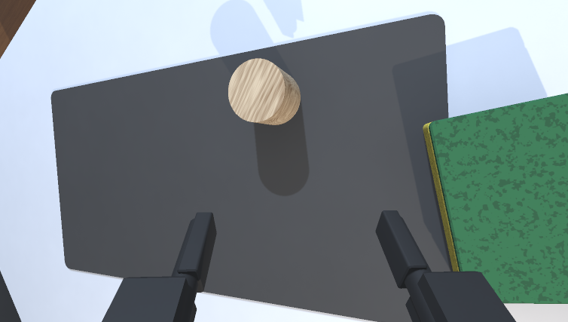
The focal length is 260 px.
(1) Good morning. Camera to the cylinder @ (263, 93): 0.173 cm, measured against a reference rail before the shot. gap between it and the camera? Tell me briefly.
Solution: About 0.173 m, going by the photo. Is 0.173 cm a typo?
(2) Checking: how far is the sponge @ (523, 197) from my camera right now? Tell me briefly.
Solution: Close to 0.138 m.
